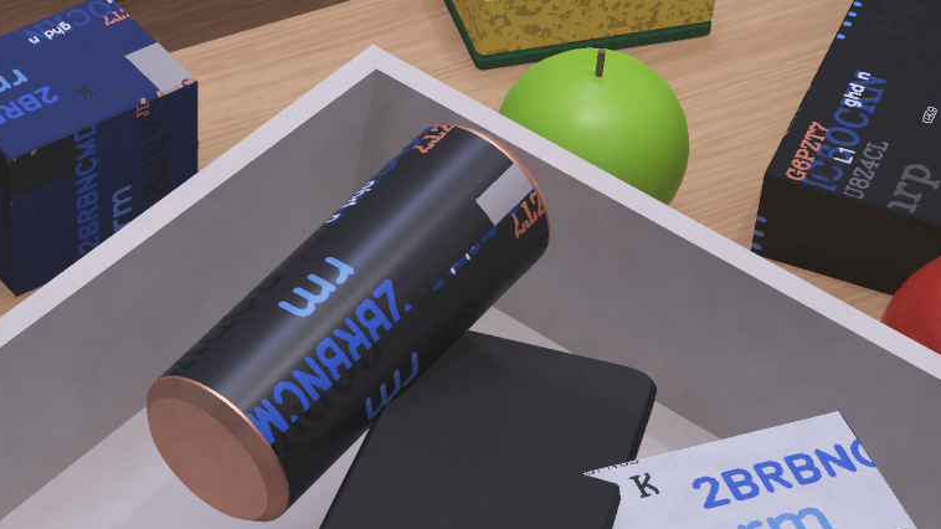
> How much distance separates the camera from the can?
895mm, roughly.
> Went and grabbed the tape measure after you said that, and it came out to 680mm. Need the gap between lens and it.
That's given as 680mm.
